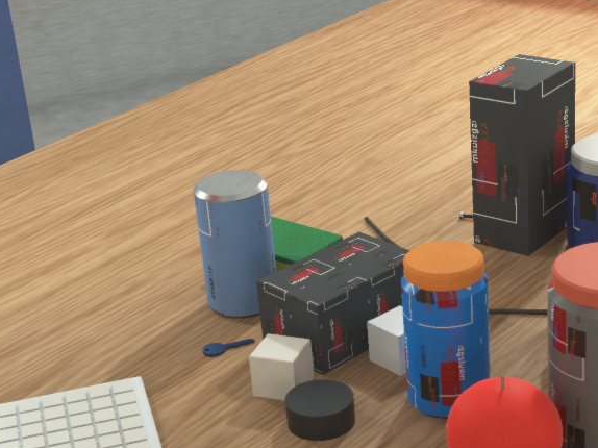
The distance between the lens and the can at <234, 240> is 117 cm.
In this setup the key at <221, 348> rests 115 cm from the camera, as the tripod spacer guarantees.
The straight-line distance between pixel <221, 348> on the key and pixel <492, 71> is 37 cm.
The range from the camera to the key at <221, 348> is 115 cm.
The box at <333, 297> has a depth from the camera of 109 cm.
